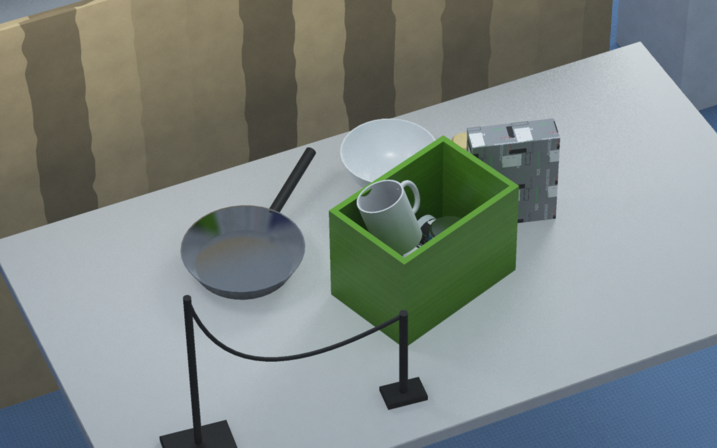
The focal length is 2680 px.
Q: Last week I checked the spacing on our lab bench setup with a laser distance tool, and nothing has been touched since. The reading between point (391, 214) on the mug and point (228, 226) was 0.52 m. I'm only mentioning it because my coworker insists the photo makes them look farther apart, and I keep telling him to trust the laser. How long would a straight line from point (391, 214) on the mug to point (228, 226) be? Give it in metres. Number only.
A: 0.52
